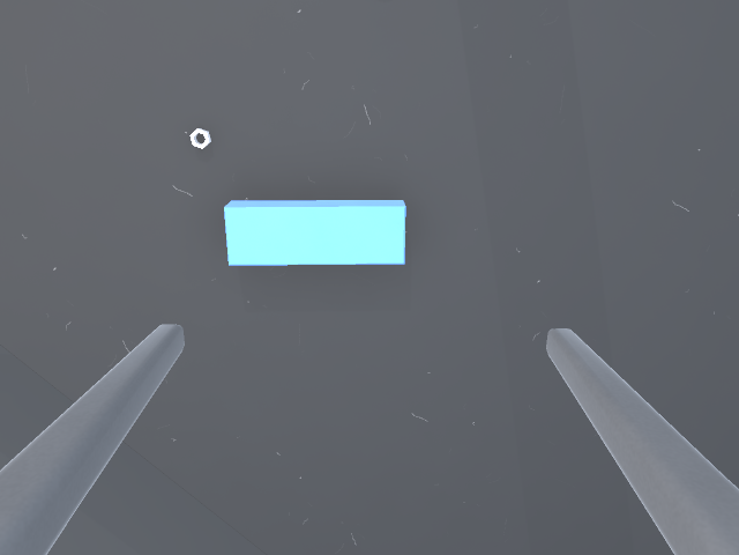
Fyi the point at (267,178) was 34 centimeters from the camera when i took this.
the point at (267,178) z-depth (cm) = 34
